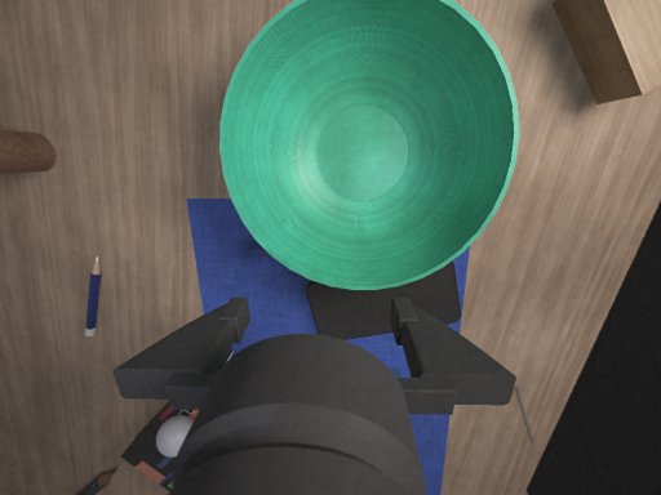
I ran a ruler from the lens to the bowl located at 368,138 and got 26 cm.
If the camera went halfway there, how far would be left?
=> 13 cm
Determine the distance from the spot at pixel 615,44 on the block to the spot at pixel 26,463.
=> about 77.9 cm
